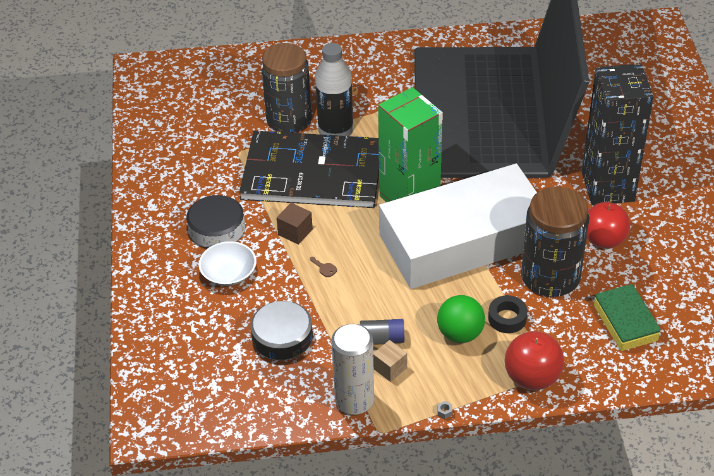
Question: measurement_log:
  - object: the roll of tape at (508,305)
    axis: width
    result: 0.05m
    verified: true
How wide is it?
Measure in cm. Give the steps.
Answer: True span ≈ 5.0 cm (given)
No estimate is needed, so the answer is 5.0 cm.
